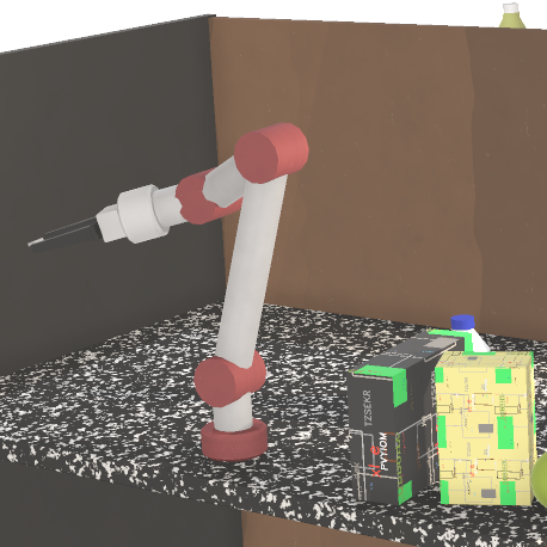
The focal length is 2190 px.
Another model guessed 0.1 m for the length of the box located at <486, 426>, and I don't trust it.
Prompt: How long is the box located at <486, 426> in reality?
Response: Somewhere around 0.18 m.

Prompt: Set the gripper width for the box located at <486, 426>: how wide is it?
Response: I'd say 0.11 m.

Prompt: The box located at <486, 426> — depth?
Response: Maybe 2.51 m.

